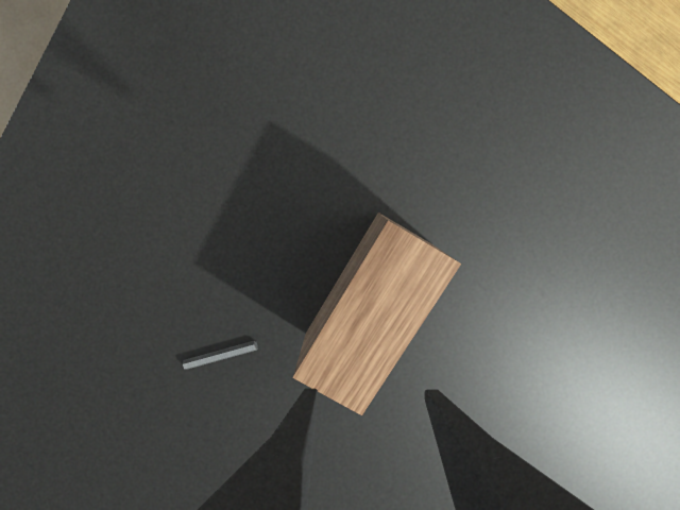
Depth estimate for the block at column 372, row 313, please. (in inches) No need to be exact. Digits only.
8

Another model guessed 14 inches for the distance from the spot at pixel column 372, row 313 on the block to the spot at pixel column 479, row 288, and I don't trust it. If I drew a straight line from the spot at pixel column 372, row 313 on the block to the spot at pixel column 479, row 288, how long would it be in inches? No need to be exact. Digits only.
4

